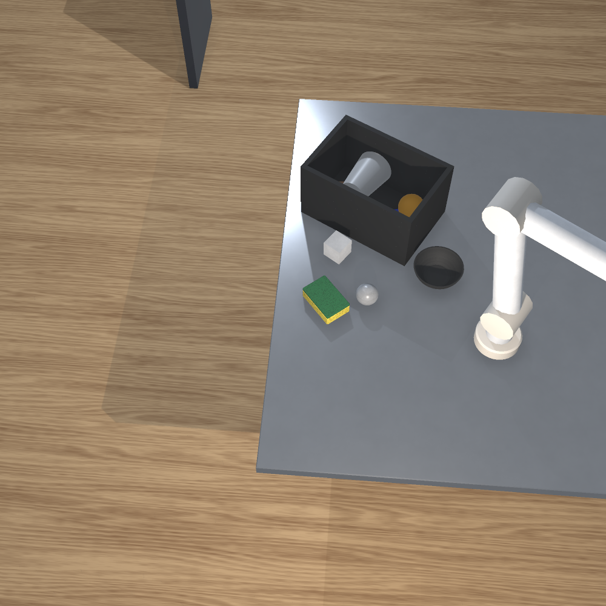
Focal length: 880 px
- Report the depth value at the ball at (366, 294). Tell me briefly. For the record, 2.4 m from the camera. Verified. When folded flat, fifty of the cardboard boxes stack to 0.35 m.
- Using the given value, 2.4 m.
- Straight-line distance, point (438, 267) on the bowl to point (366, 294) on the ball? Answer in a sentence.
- It comes to 0.25 m.
